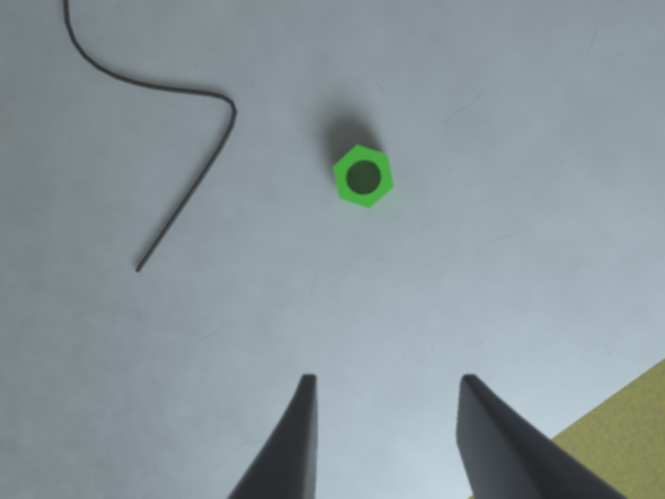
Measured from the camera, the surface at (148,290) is 348mm away.
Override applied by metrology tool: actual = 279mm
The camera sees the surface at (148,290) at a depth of 279mm.
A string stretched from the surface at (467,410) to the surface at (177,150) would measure 245mm.
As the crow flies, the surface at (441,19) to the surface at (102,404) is 322mm.
